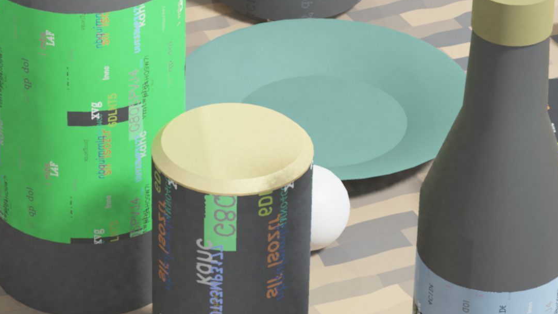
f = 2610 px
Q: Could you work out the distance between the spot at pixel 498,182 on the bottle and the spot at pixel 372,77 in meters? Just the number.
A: 0.364
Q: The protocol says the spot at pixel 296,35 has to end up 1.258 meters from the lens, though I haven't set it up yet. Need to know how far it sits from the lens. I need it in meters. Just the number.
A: 1.343
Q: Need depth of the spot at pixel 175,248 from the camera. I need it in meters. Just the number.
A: 1.056
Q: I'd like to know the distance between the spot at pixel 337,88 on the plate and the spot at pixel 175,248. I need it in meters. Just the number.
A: 0.282
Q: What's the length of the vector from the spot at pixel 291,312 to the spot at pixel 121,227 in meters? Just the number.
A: 0.1
